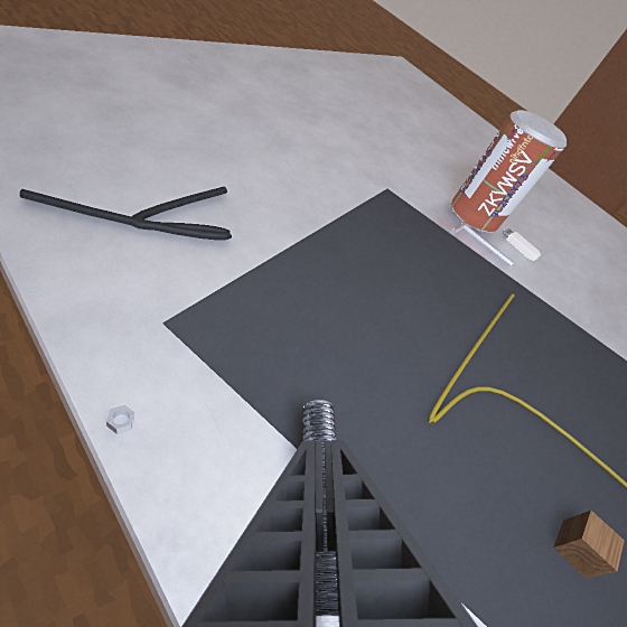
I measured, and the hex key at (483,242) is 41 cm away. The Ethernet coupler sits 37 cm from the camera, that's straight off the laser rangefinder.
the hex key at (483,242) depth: 41 cm
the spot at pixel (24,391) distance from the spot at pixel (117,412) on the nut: 90.1 cm
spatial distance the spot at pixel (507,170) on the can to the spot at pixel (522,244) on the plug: 8.2 cm
